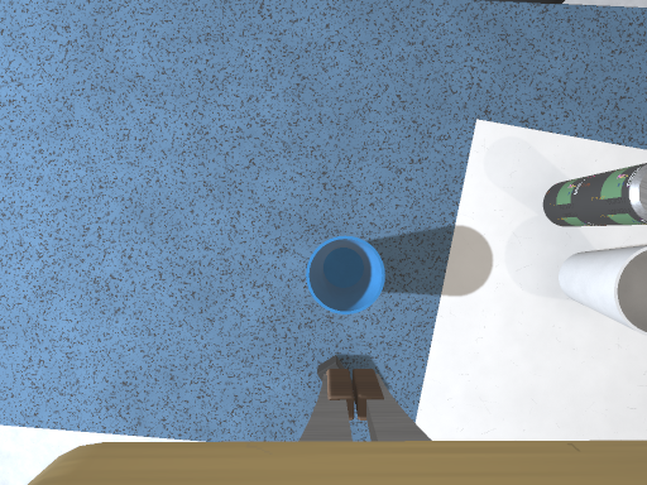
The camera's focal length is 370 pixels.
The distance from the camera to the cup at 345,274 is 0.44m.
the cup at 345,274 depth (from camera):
0.44m
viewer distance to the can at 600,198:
0.34m
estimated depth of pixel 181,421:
0.46m
